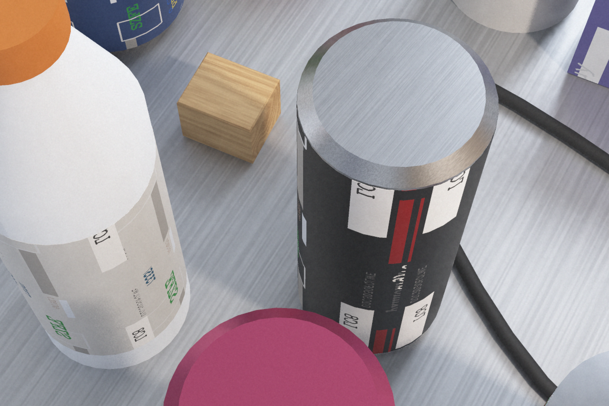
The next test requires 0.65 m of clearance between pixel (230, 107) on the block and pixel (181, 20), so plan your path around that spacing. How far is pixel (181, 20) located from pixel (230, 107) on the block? 0.069 m.
